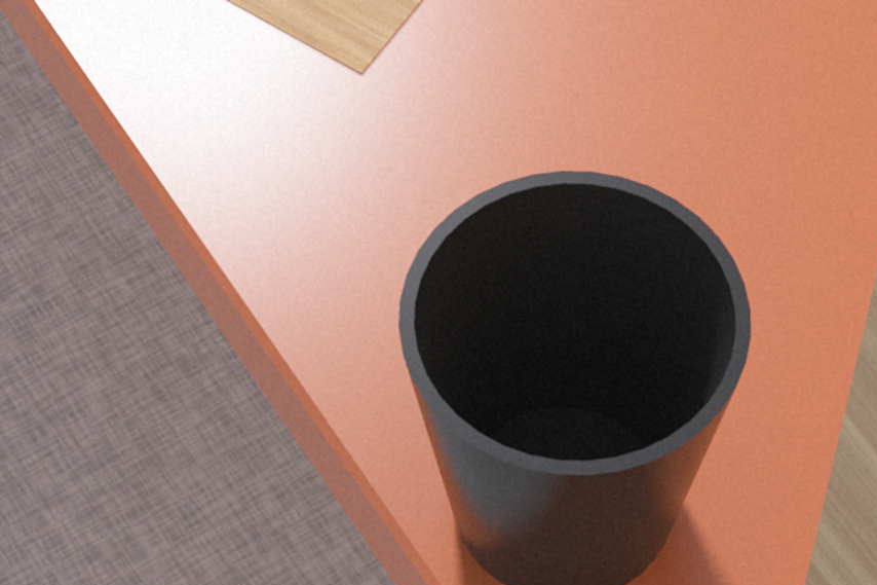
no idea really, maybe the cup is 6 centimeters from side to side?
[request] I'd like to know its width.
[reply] That'd be about 7 centimeters.
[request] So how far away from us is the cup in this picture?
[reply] The depth is 64 centimeters.
